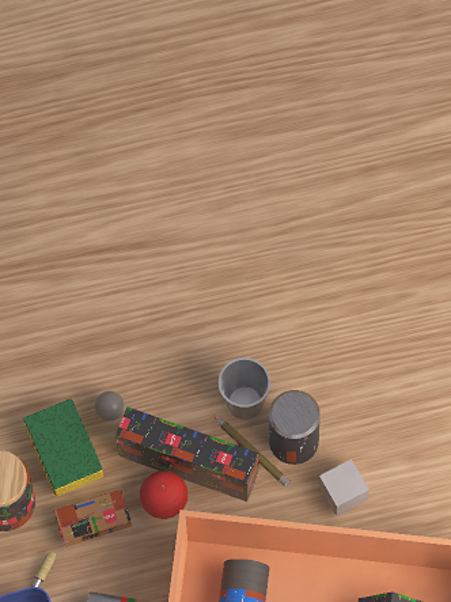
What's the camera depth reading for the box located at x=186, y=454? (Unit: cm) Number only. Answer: 403
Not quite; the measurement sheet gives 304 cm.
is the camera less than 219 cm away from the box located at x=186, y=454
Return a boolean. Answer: false
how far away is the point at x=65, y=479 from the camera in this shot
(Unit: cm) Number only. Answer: 307
